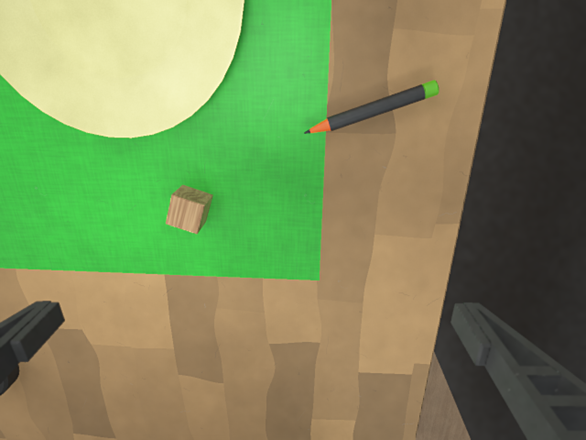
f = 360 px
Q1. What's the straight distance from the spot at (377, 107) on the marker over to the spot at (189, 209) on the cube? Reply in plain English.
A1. A straight line from the spot at (377, 107) on the marker to the spot at (189, 209) on the cube would be 18.2 cm long.

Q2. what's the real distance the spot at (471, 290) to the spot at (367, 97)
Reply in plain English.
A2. The spot at (471, 290) and the spot at (367, 97) are 62.1 cm apart.

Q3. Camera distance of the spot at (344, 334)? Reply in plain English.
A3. The range from the camera to the spot at (344, 334) is 39.7 cm.

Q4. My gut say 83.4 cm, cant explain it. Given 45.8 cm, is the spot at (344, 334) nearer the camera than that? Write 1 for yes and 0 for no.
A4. 1

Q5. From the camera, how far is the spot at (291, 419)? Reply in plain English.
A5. Along the camera's viewing axis, the spot at (291, 419) is 45.5 cm out.

